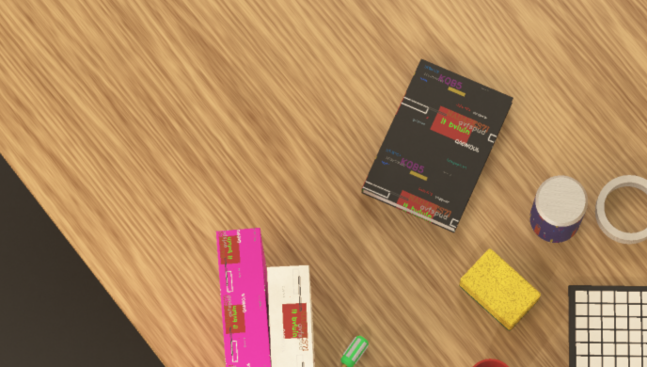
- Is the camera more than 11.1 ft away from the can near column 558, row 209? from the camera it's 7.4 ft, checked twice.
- no
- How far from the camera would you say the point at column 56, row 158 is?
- 7.7 ft.
